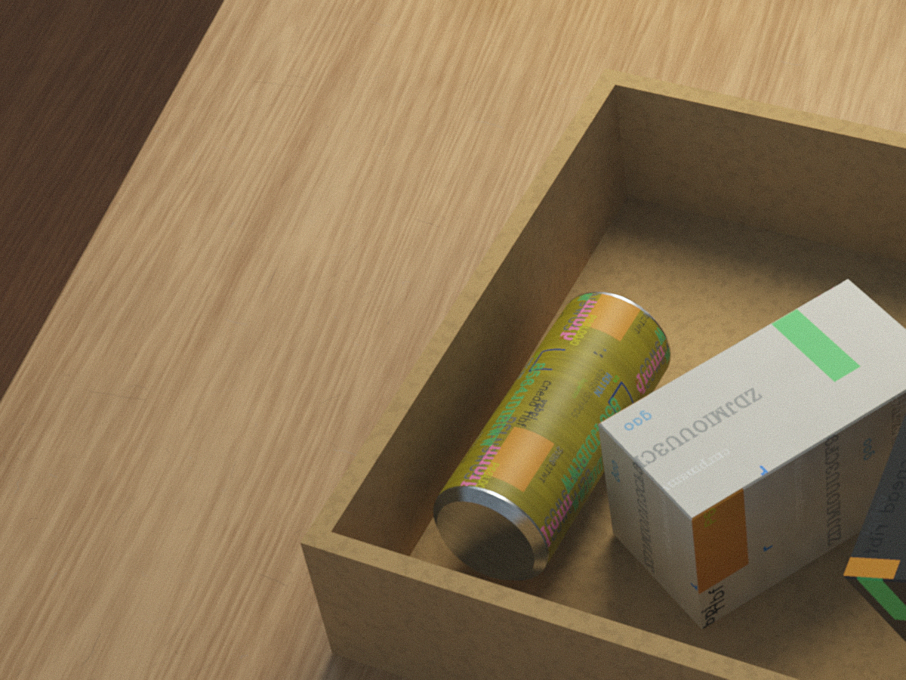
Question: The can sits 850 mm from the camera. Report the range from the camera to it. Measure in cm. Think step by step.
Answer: Distance from the camera = 85.0 cm, as given
Answer: 85.0 cm
